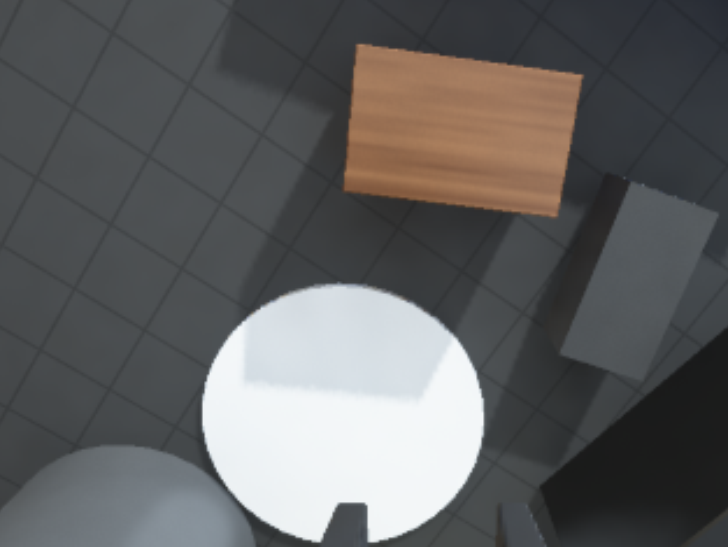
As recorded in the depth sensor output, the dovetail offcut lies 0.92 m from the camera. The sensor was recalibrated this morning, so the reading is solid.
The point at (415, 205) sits 0.24 m from the camera.
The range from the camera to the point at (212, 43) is 0.23 m.
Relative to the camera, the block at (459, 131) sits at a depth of 0.19 m.
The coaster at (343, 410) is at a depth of 0.25 m.
